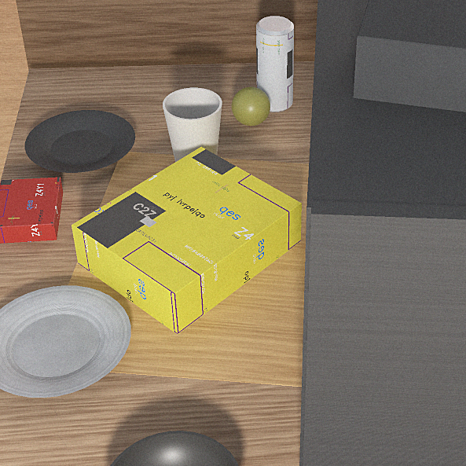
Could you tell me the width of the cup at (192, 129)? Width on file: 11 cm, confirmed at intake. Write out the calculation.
Physical size ≈ 11.0 cm (your figure)
So the width is 11.0 cm.
